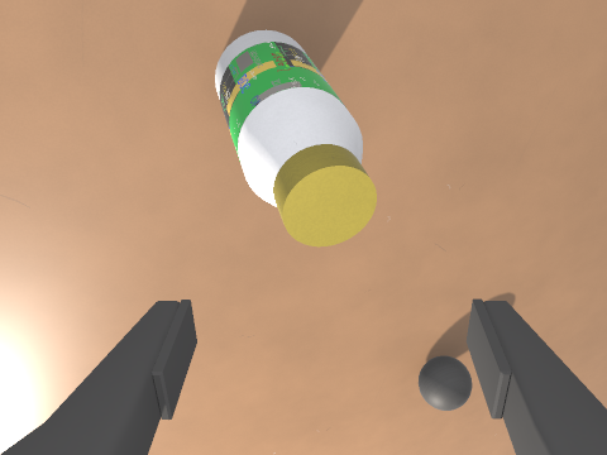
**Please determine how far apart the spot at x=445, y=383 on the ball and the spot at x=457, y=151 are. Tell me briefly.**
The distance is about 17.8 cm.

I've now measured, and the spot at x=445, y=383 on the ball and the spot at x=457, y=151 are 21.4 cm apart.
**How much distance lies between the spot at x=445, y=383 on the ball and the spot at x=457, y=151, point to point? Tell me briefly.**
According to the information above, 21.4 cm.

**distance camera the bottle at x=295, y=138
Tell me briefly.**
20 cm.

